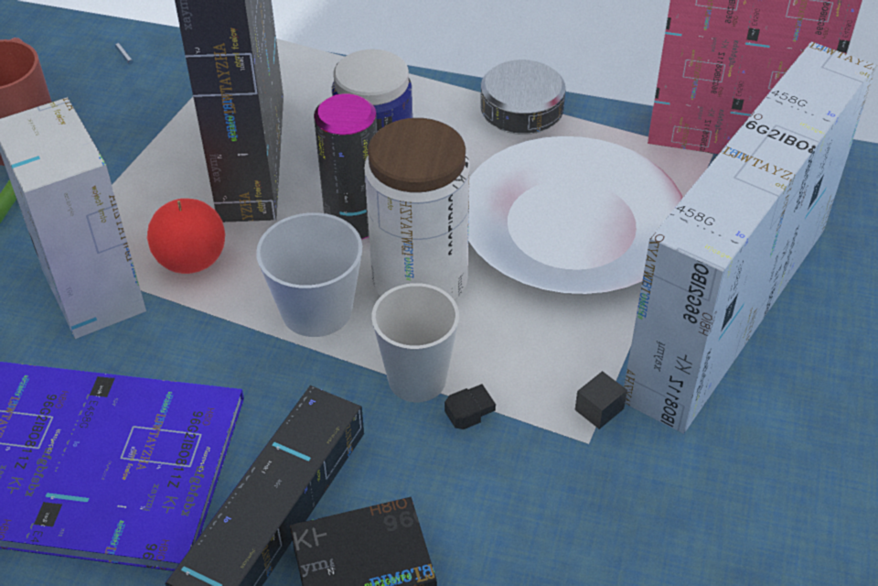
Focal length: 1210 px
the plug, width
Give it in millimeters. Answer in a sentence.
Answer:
My estimate is 39 millimeters.
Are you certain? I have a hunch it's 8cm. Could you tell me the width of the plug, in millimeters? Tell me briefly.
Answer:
About 39 millimeters across.
